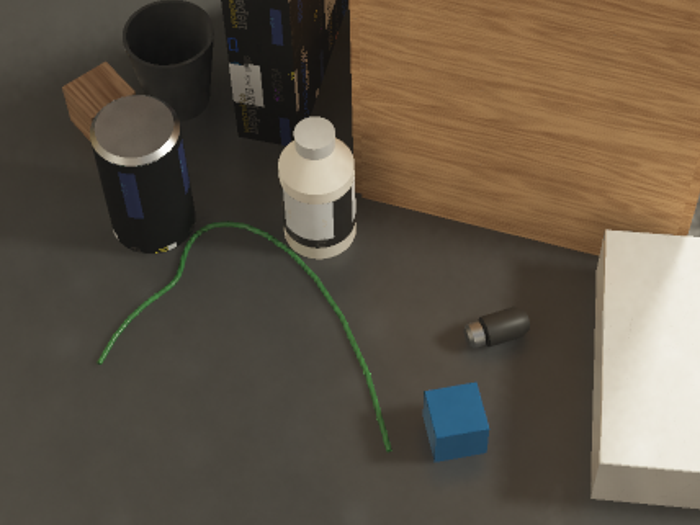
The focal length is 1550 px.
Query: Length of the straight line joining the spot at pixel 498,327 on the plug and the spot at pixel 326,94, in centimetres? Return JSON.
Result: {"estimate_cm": 27.6}
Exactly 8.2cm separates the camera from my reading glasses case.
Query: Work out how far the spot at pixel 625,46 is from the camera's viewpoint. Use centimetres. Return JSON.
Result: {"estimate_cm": 100.1}
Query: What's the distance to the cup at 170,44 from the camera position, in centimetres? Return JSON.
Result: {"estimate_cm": 127.8}
